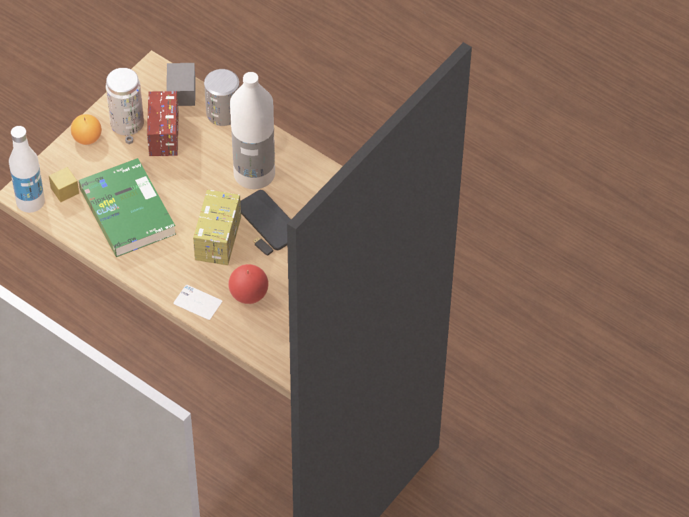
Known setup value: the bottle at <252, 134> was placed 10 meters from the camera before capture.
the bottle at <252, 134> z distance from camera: 10 meters.
